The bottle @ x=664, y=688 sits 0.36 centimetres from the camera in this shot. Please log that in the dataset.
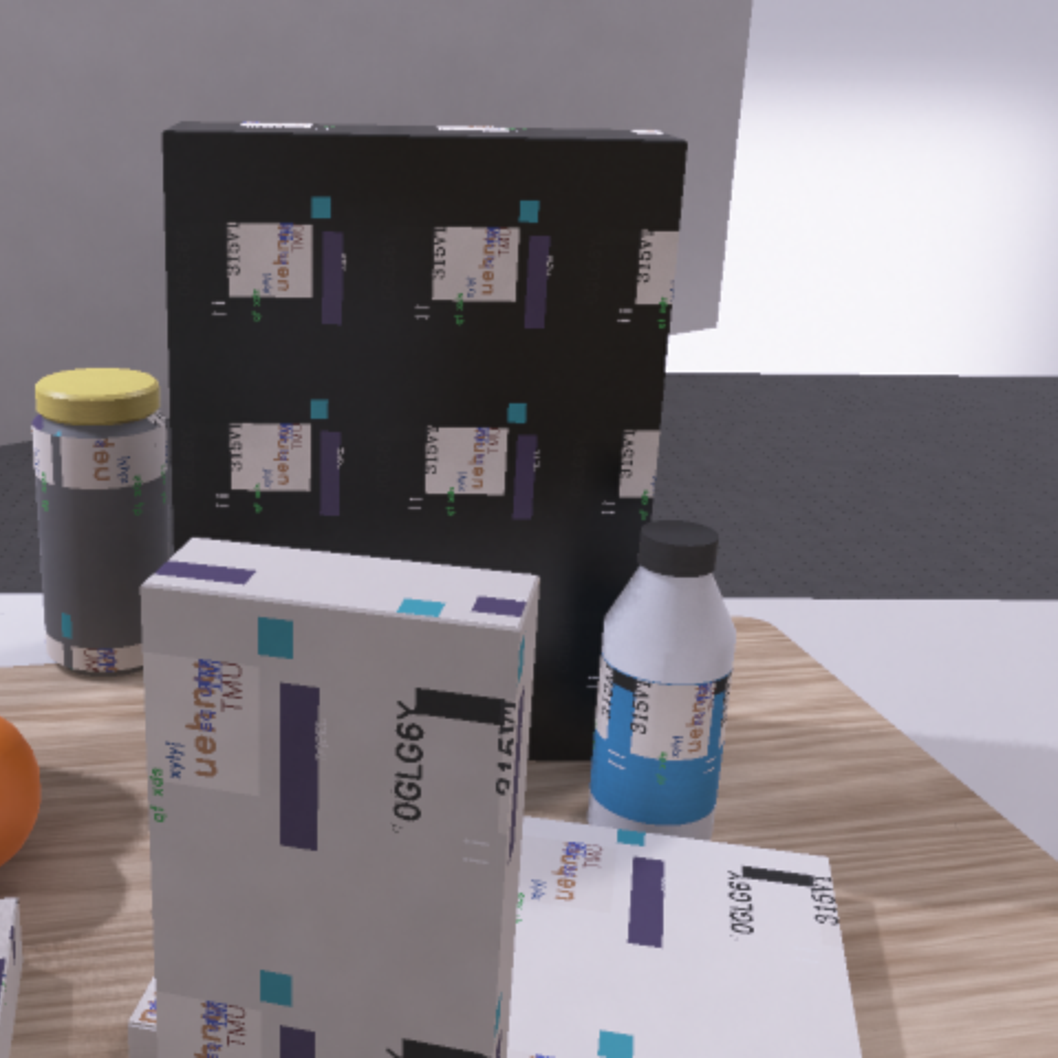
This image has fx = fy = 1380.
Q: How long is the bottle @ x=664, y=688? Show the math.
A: 0.36 centimetres can't be right, so I'll go by the picture.
Depth ≈ 55.1 cm
Edge pixels: (647, 831), (682, 520)
Size in pixels = √((682 − 647)² + (831 − 520)²) = 313 px
Real size = depth × size in pixels ÷ focal length = 55.1 × 313 ÷ 1380 = 12.5 cm
